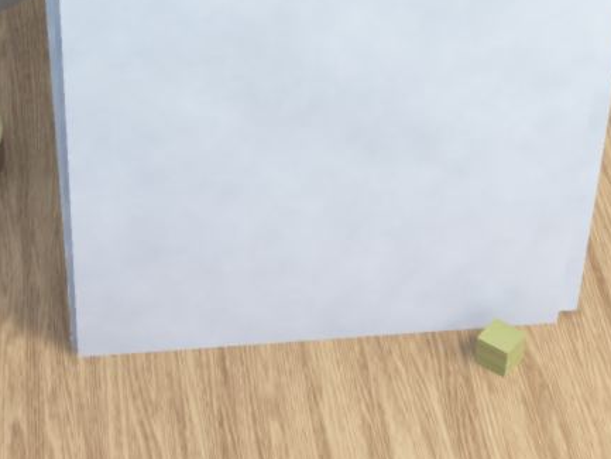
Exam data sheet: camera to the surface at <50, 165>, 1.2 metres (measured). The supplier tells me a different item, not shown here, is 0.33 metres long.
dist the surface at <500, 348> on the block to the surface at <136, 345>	0.2 metres
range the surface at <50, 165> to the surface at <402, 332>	0.2 metres
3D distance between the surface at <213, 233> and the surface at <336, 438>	0.1 metres
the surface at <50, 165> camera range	1.2 metres
